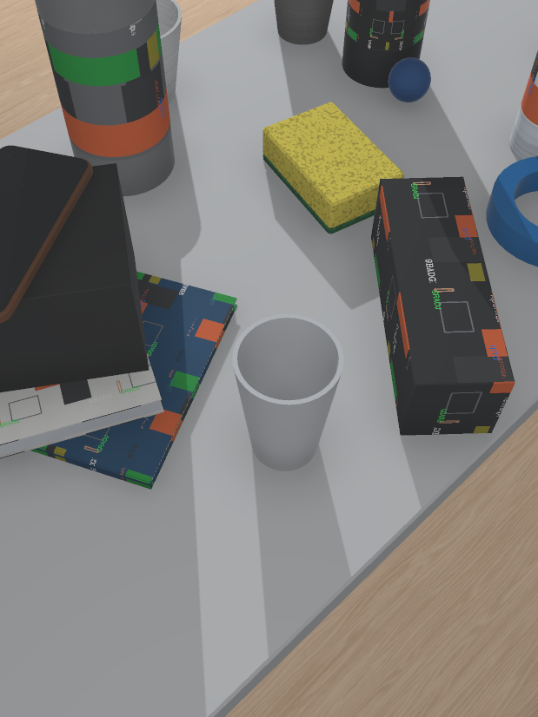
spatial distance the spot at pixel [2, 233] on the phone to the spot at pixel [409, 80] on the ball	16.7 inches
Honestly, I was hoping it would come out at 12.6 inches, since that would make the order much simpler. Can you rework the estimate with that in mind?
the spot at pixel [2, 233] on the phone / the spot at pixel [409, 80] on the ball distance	16.7 inches
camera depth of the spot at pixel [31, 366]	20.9 inches
